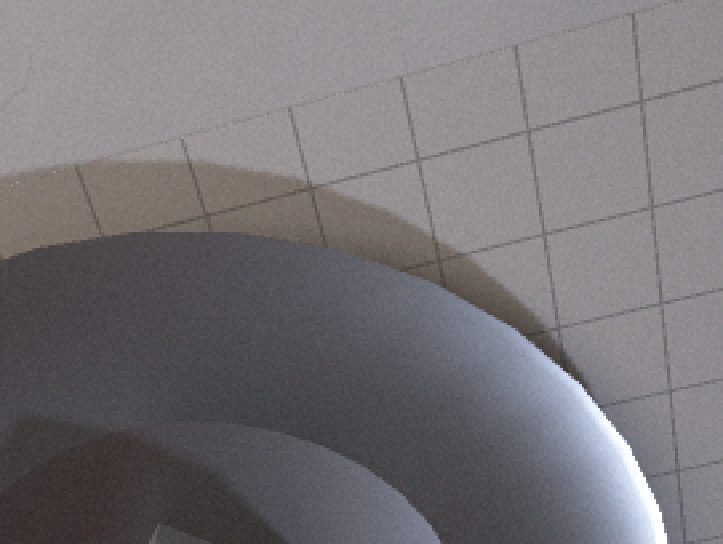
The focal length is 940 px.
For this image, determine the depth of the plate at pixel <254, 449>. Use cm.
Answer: 23.7 cm, roughly.
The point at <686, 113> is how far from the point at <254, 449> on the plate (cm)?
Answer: Close to 12.8 cm.
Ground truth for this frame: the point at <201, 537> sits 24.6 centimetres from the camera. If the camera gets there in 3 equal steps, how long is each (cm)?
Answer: That comes to 8.2 cm.
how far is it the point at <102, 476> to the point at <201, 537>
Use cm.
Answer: I get 3.2 cm.
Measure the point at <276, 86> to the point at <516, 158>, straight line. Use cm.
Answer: Straight line: 5.6 cm.
